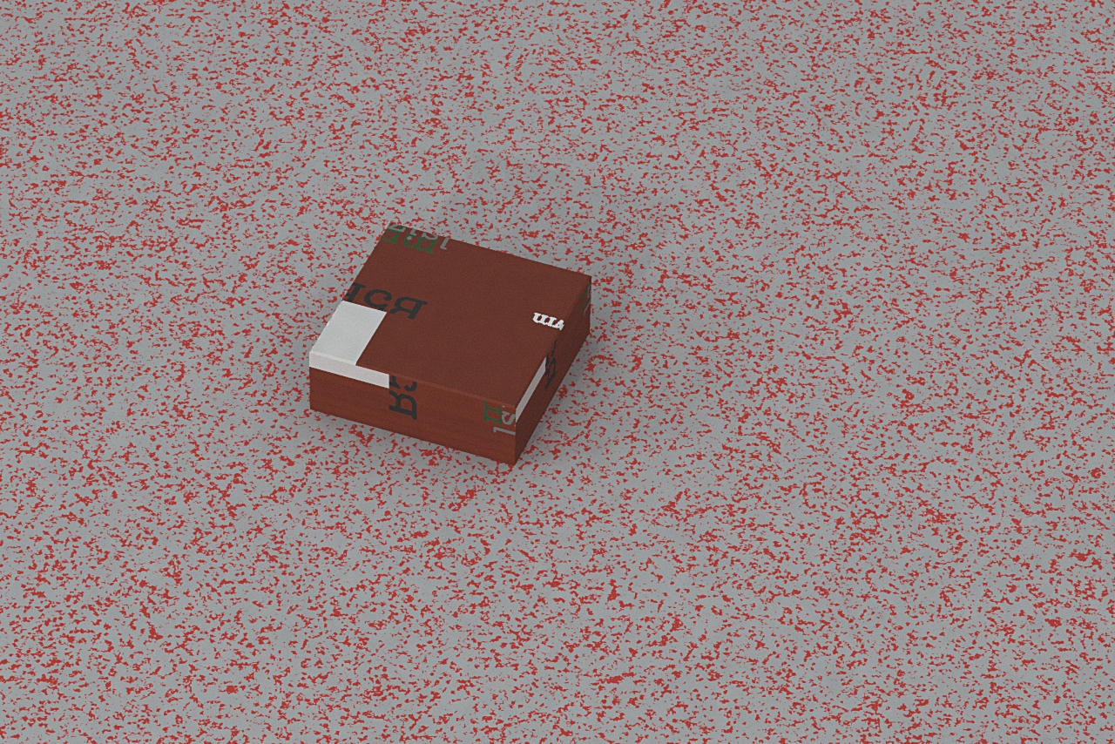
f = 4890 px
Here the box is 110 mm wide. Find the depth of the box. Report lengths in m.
2.23m

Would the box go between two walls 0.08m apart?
no

